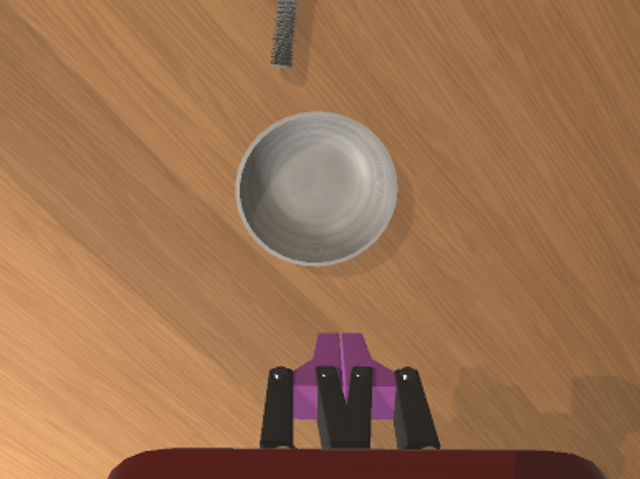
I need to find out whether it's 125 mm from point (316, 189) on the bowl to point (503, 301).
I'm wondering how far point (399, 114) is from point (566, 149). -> 127 mm.
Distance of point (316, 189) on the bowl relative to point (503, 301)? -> 187 mm.
